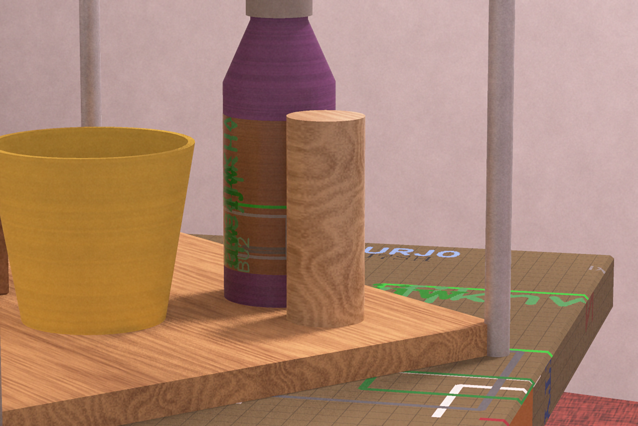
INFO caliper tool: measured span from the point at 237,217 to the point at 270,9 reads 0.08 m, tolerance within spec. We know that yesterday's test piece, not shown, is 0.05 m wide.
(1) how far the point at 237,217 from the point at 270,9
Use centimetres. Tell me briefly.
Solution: Based on your figure, 8 centimetres.
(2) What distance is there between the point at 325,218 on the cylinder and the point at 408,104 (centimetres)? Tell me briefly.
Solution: It comes to 208.8 centimetres.
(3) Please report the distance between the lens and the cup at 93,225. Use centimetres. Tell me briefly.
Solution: The camera is 83.9 centimetres from the cup at 93,225.
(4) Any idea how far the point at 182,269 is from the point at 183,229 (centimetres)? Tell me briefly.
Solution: Straight line: 216.6 centimetres.
